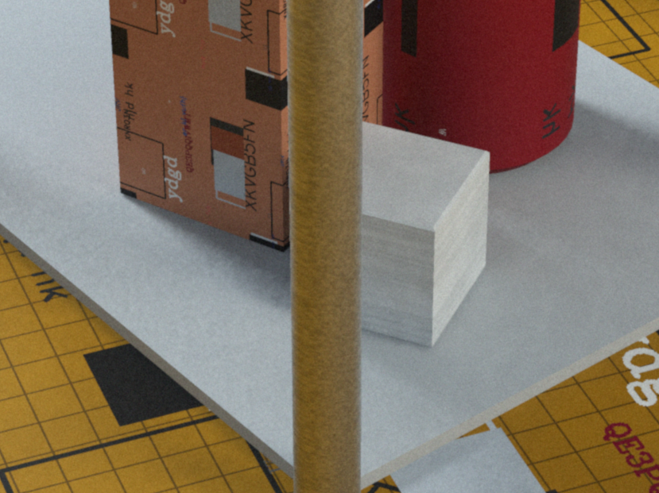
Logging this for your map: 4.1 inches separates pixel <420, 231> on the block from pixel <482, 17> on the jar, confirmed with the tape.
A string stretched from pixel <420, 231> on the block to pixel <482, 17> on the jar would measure 4.1 inches.
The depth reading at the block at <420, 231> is 35.6 inches.
